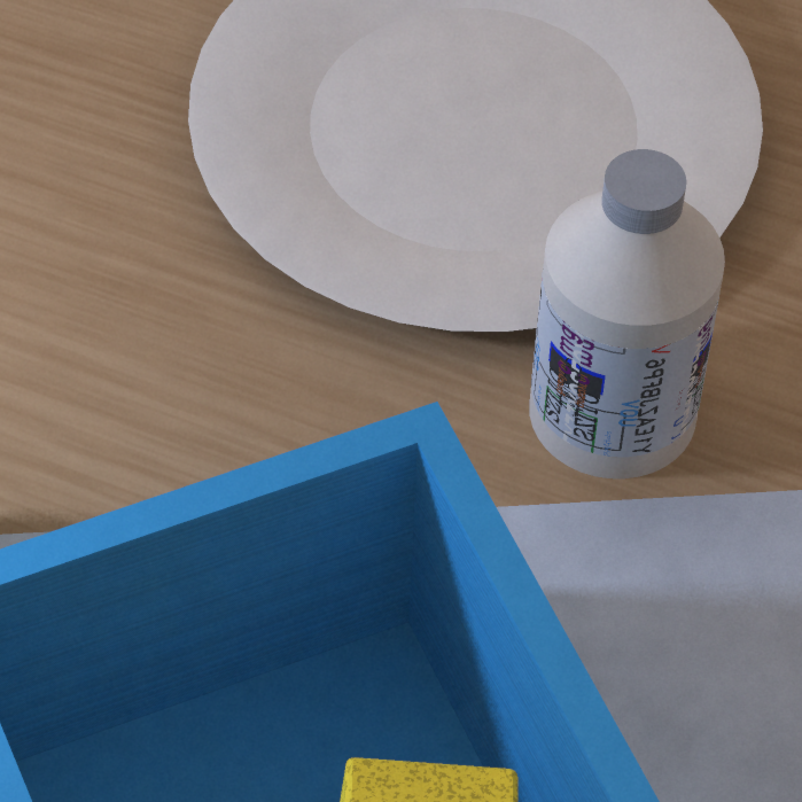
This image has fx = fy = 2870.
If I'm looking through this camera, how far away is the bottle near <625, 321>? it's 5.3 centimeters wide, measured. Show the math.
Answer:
Real size = 5.3 cm (as stated)
Edge pixels: (540, 299), (713, 328)
Size in the image = √((713 − 540)² + (328 − 299)²) = 175 px
Depth = focal length × real size / size in the image = 2870 × 5.3 / 175 = 86.9 cm
